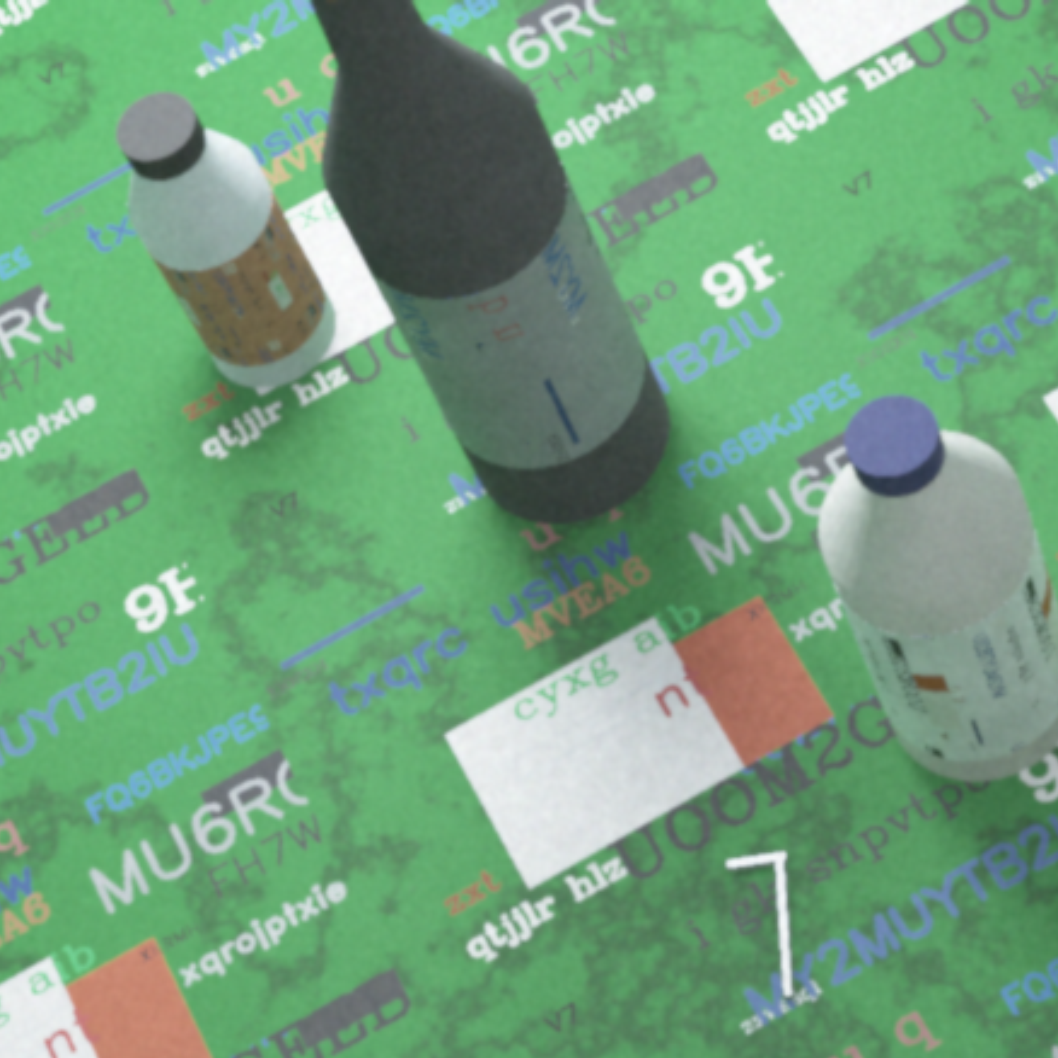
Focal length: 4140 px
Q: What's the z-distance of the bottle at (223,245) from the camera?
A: 4.9 ft
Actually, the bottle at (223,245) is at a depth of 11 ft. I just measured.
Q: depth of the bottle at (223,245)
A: 11 ft
